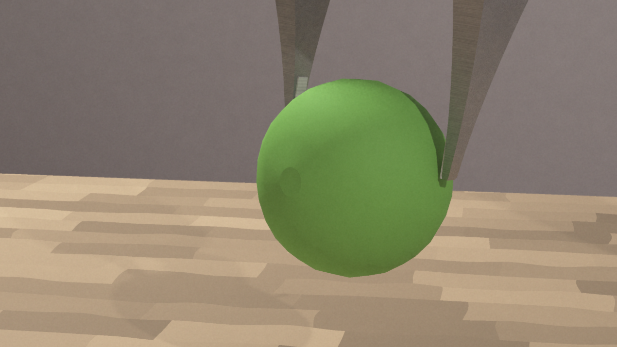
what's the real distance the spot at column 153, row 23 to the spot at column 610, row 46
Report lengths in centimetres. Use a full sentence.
The 3D distance between the spot at column 153, row 23 and the spot at column 610, row 46 comes to 131.8 cm.

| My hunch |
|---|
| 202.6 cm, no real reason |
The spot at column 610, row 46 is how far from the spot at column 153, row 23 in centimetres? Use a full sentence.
The Euclidean distance from the spot at column 153, row 23 to the spot at column 610, row 46 measures 131.8 cm.

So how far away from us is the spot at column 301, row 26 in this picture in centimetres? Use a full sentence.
The spot at column 301, row 26 has a depth from the camera of 47.6 cm.

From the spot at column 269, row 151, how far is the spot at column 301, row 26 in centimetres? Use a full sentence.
The distance from the spot at column 269, row 151 to the spot at column 301, row 26 is 6.1 cm.

